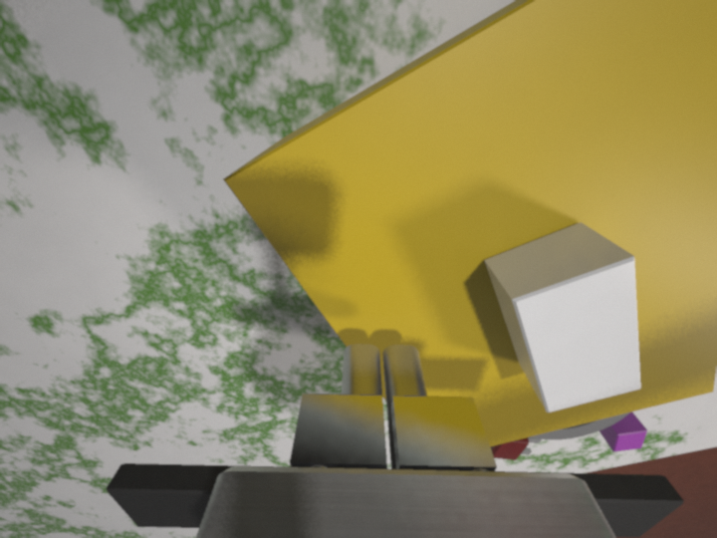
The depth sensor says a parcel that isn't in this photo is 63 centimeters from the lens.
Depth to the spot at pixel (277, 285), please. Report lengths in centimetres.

Roughly 22.8 cm from the viewpoint.

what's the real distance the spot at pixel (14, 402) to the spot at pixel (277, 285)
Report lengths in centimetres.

Roughly 31.5 cm.

